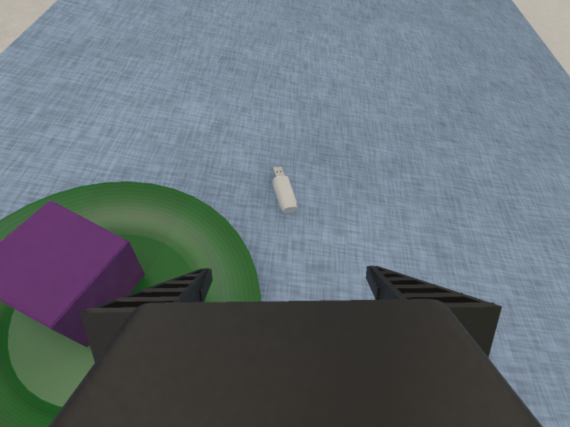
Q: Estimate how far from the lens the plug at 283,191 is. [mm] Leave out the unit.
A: 267
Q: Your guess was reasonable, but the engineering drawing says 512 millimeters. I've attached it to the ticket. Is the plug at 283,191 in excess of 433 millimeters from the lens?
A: yes
